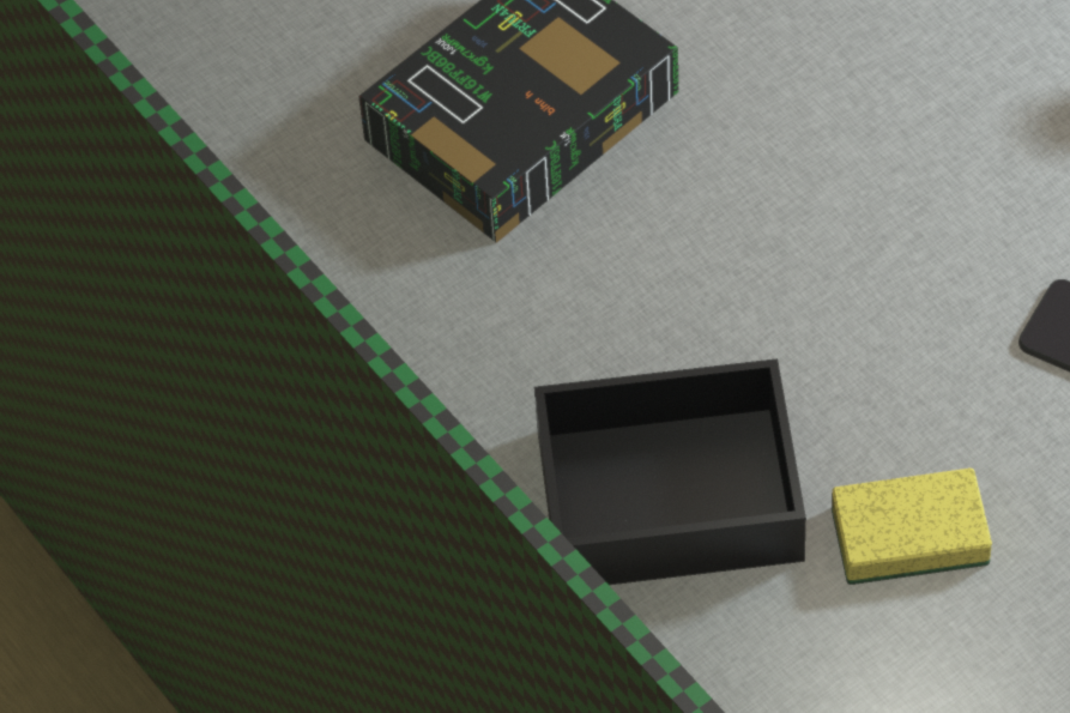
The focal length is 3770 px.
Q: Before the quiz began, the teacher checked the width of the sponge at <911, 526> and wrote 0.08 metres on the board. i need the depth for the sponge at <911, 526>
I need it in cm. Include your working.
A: Real size = 8.0 cm (given)
Opposite edges: (904, 477), (918, 574)
Size in pixels = √((918 - 904)² + (574 - 477)²) = 98 px
Depth = focal length × real size / size in pixels = 3770 × 8.0 / 98 = 307.8 cm
